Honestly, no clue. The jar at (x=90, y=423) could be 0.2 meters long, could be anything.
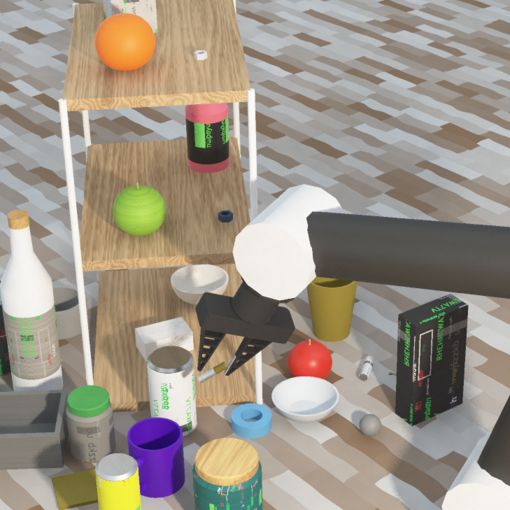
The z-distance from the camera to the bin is 1.9 meters.
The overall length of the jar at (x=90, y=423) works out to 0.1 meters.
